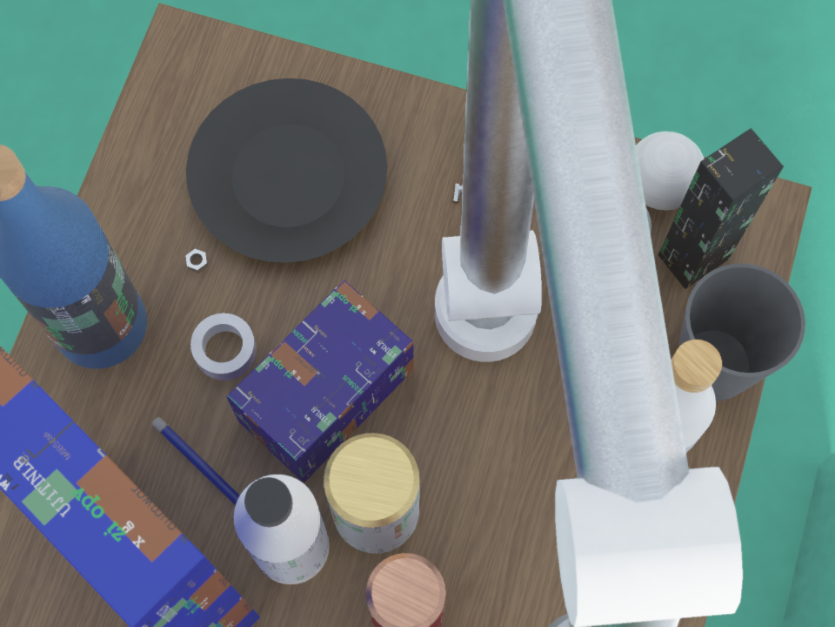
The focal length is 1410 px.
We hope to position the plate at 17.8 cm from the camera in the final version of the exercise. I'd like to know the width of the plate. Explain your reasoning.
Depth ≈ 115.4 cm
Edge pixels: (186, 170), (386, 170)
Size in the image = 386 − 186 = 200 px
Physical size = depth × size in the image / focal length = 115.4 × 200 / 1410 = 16.4 cm
